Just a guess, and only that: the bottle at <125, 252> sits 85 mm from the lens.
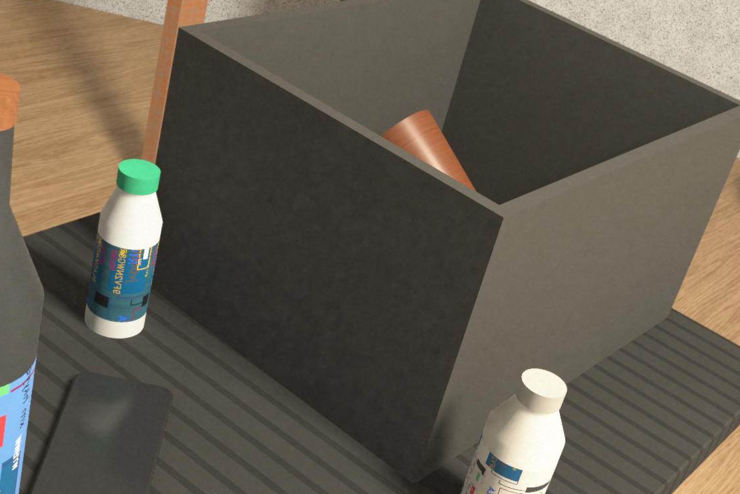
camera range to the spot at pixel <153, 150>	2600 mm
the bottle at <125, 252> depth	891 mm
